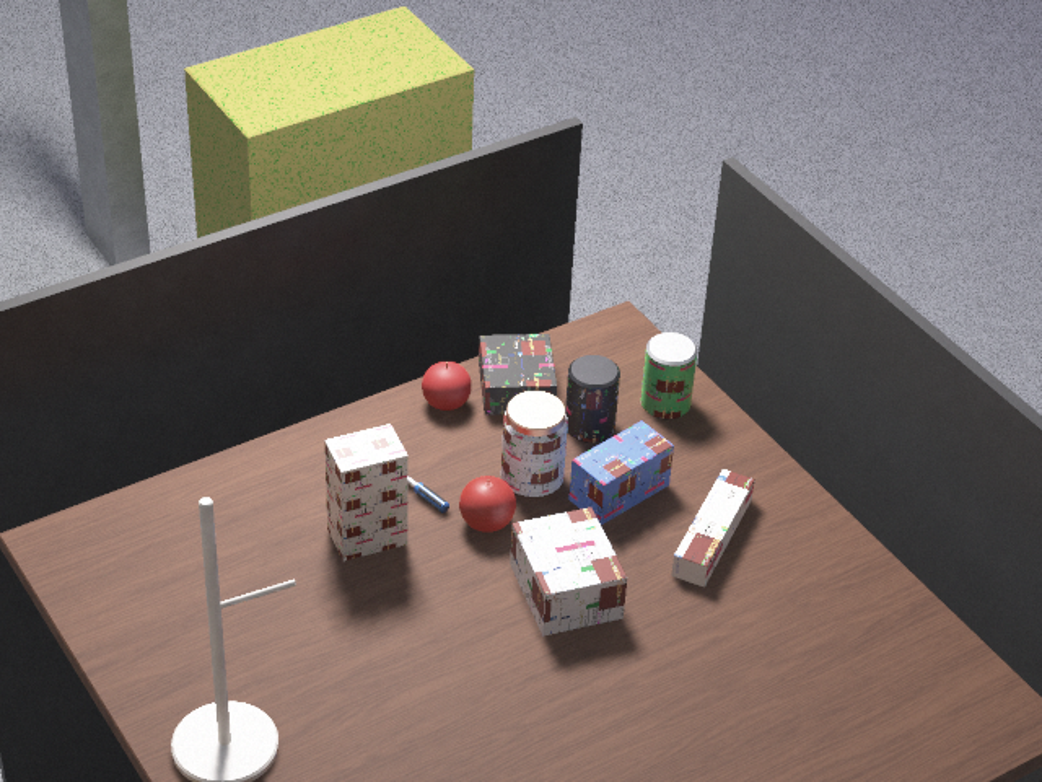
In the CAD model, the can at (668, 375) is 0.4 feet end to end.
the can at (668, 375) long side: 0.4 feet
